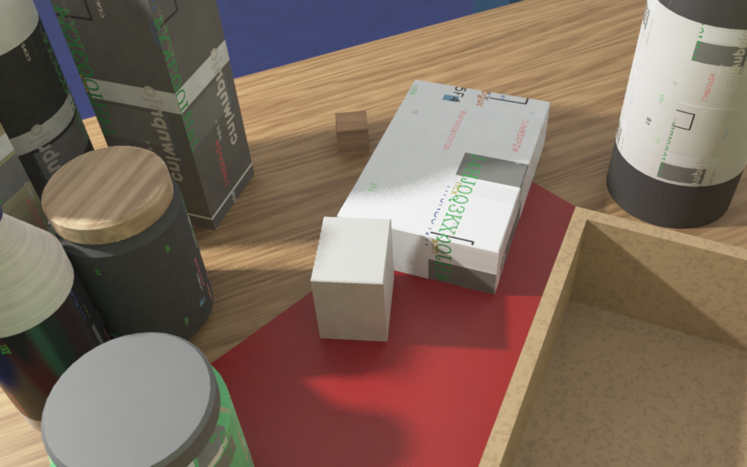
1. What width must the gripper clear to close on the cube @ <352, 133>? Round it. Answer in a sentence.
The width of the cube @ <352, 133> is 1 inch.
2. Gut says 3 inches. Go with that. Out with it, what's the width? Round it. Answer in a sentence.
The span of the cube @ <352, 133> from edge to edge is 1 inch.
